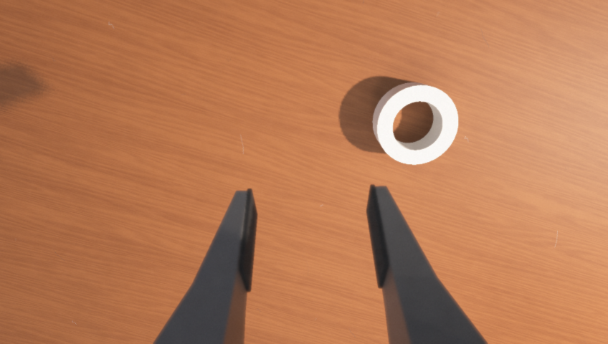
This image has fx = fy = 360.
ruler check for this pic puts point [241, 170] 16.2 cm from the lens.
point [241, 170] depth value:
16.2 cm
